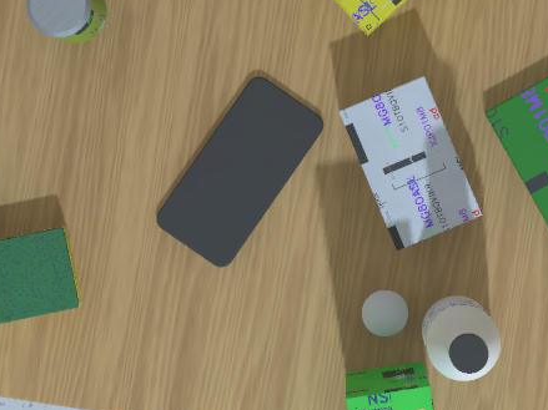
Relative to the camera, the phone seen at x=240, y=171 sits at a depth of 2.11 metres.
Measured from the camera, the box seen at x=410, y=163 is 2.05 metres away.
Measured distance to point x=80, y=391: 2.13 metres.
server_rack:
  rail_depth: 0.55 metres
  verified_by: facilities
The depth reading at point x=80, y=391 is 2.13 metres.
